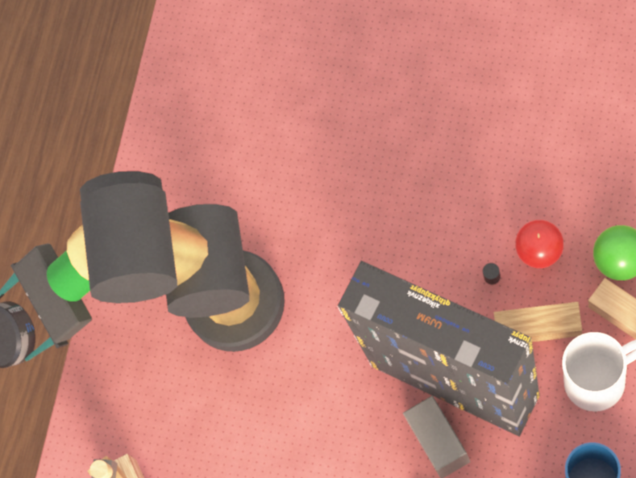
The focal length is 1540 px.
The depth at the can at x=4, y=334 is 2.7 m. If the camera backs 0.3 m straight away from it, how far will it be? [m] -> 3
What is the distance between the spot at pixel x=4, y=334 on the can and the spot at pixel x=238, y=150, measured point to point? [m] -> 0.55
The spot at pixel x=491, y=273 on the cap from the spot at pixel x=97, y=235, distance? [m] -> 0.72
